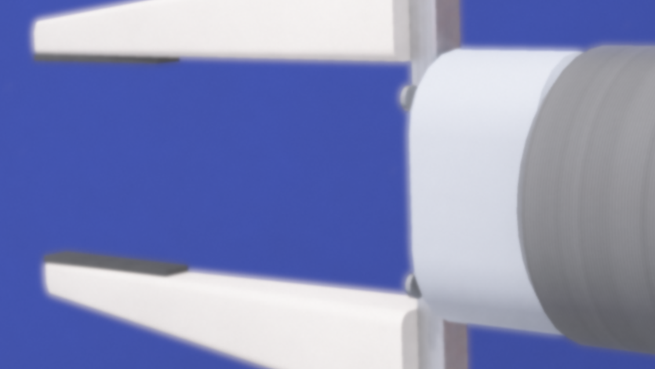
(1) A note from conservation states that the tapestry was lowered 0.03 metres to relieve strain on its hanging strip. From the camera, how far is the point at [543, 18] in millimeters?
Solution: Its depth is about 1422 mm.
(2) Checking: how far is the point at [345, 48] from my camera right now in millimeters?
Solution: Roughly 341 mm.
